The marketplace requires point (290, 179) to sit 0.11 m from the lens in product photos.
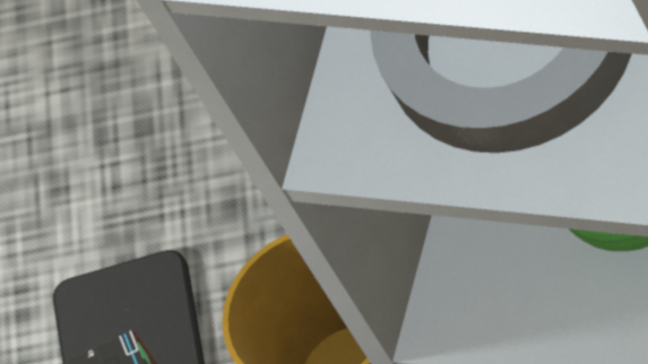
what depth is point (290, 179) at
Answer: 3.16 m
